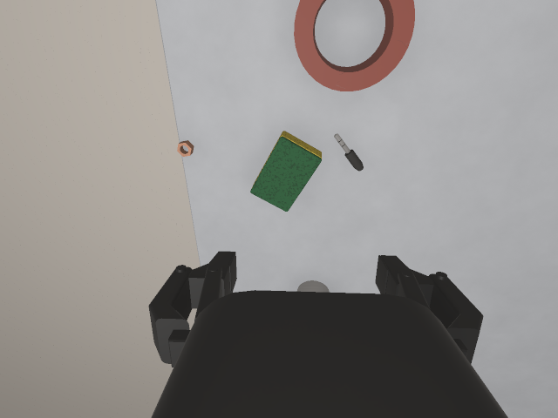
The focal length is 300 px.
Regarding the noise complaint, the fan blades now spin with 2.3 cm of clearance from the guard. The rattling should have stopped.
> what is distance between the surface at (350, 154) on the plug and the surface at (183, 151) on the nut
23 cm.
